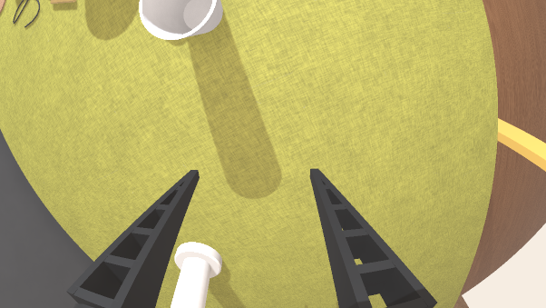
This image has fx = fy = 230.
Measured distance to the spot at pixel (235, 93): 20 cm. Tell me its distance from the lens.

20 cm

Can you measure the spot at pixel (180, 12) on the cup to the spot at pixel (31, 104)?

About 26 cm

